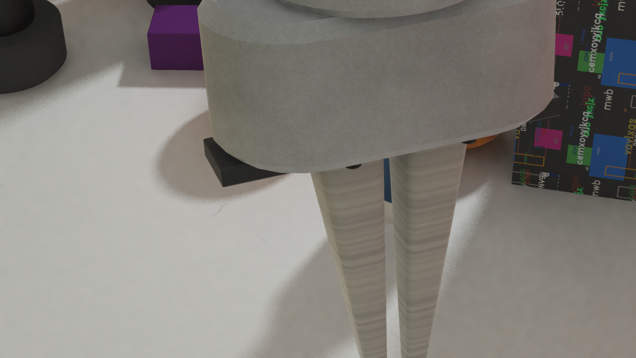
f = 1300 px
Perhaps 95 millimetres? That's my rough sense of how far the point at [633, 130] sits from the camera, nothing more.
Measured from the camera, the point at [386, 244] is 722 millimetres away.
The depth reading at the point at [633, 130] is 716 millimetres.
